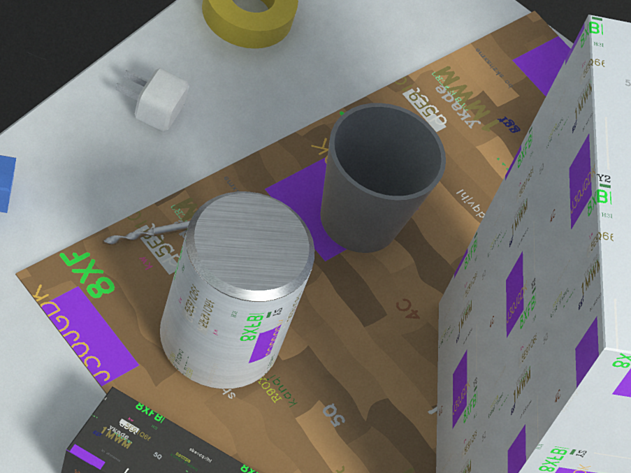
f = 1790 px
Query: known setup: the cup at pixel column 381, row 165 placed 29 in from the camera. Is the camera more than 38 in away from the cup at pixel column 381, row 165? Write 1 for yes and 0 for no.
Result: 0
